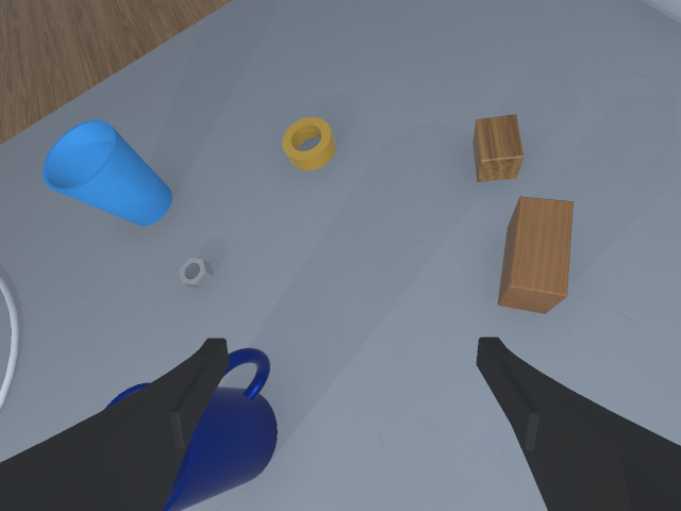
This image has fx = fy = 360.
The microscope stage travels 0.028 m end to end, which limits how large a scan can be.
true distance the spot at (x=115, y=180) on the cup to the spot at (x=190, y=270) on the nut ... 0.104 m
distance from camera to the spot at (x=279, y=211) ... 0.362 m
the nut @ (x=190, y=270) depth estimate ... 0.355 m
